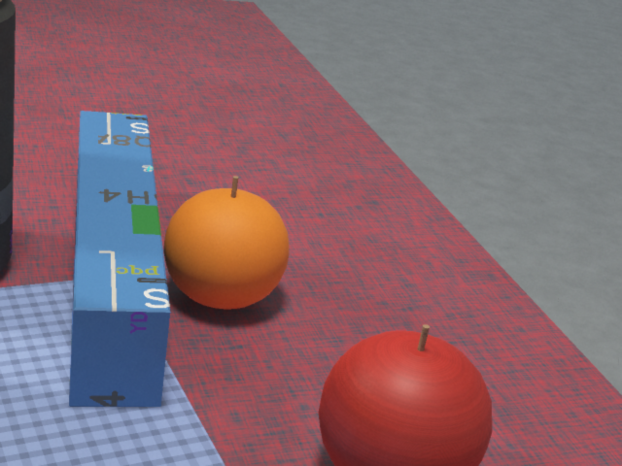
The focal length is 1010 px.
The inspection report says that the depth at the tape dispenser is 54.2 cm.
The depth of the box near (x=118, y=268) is 41.3 cm.
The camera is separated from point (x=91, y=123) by 54.1 cm.
